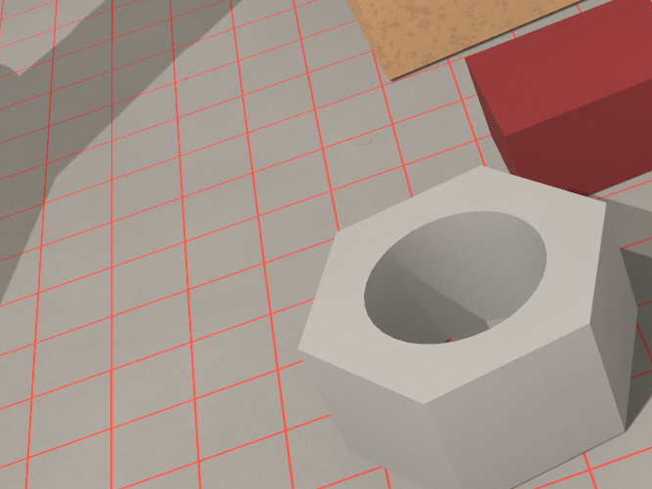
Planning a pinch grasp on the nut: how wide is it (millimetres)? 43 mm.
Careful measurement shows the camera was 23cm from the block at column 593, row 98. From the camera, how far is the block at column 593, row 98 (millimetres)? 230 mm.
